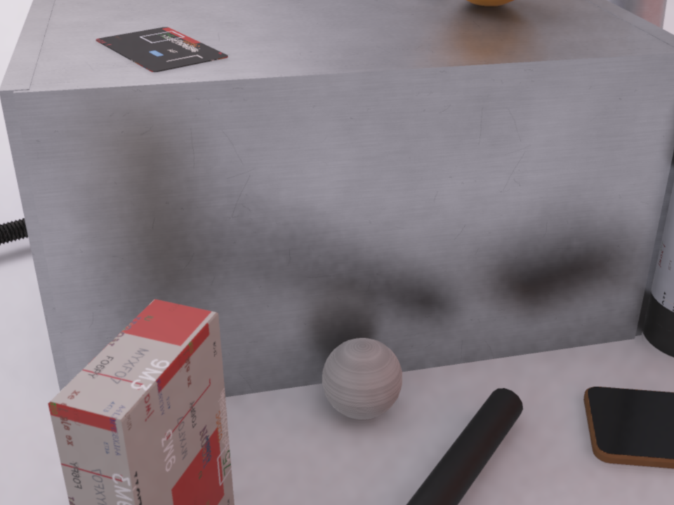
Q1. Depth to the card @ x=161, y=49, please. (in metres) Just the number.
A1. 0.565

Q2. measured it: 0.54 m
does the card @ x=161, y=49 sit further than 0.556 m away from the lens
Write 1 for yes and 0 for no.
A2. 0

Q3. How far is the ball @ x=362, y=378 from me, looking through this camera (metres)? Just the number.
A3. 0.552

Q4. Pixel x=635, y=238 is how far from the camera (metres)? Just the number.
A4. 0.613

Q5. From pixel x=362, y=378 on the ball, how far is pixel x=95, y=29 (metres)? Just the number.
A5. 0.294

